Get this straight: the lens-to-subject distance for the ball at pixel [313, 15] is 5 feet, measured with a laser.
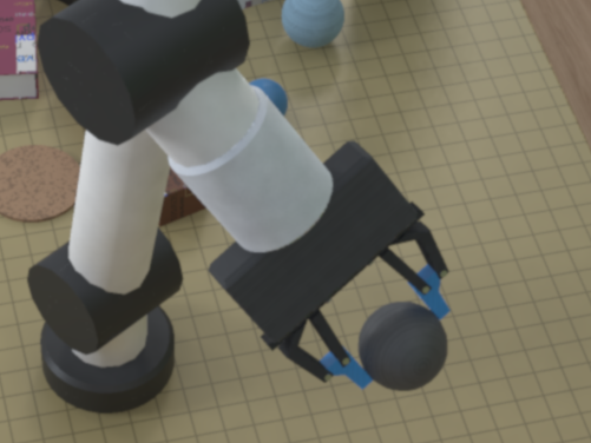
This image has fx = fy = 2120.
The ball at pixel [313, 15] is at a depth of 5 feet.
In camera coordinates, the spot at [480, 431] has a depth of 4 feet.
